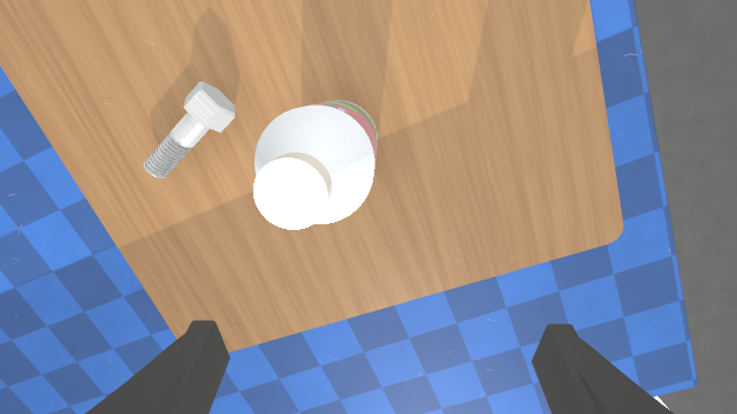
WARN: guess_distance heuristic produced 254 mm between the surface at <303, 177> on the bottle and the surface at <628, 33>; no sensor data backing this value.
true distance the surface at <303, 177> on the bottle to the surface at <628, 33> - 278 mm
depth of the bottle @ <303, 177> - 135 mm
